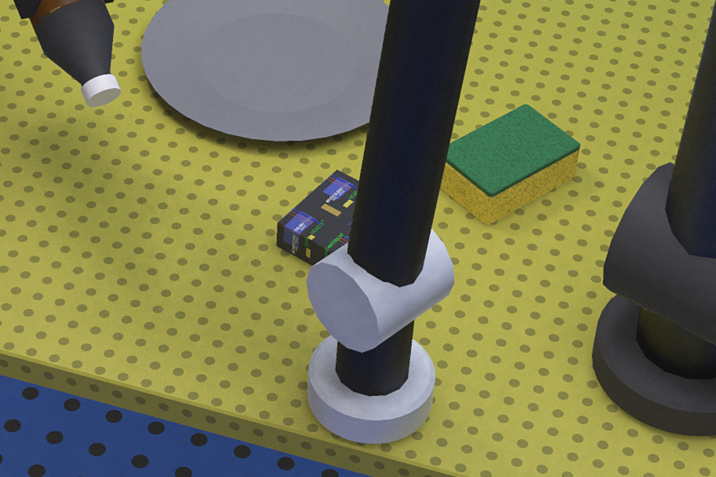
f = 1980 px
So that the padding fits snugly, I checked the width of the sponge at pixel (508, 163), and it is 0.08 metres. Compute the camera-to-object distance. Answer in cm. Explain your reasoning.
Physical span ≈ 8.0 cm (from the question)
Endpoints: (487, 124), (530, 201)
Span in pixels = √((530 − 487)² + (201 − 124)²) = 88 px
Depth = focal length × physical span / span in pixels = 1980 × 8.0 / 88 = 180.0 cm
